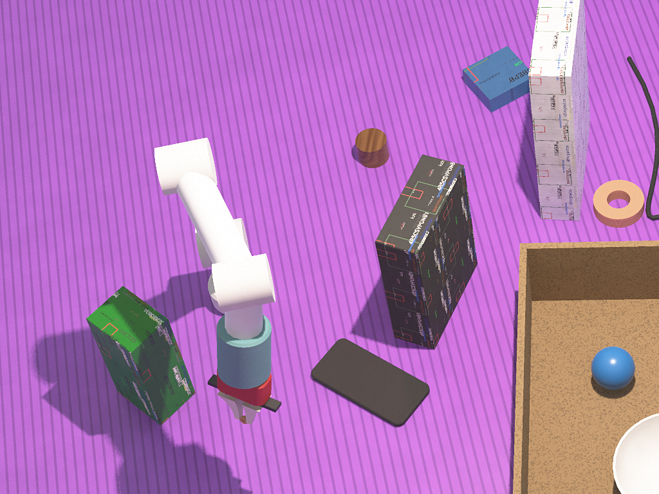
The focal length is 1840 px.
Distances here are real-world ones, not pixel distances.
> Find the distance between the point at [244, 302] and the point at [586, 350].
0.54 m
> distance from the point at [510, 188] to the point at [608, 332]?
0.29 m
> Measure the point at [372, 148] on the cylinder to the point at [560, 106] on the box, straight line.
0.36 m
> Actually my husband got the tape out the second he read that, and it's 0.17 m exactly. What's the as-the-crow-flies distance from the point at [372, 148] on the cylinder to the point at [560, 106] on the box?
0.17 m
